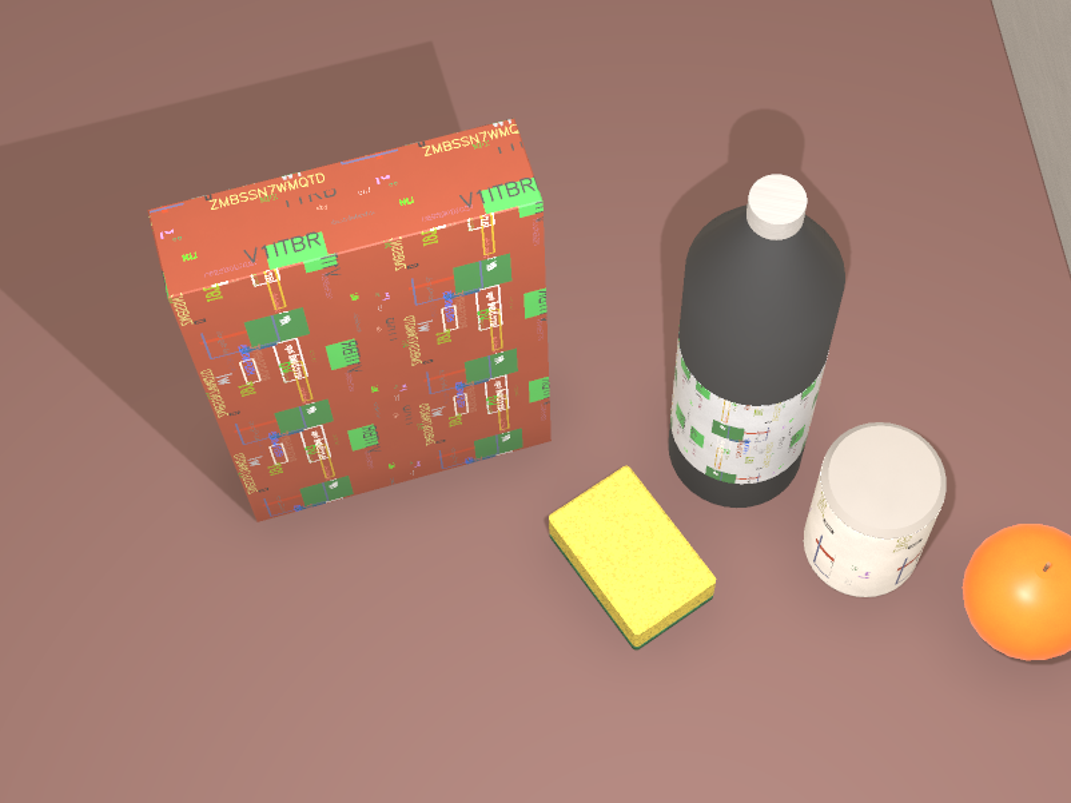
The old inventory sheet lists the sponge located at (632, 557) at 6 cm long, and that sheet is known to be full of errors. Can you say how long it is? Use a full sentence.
The overall length of the sponge located at (632, 557) works out to 10 cm.
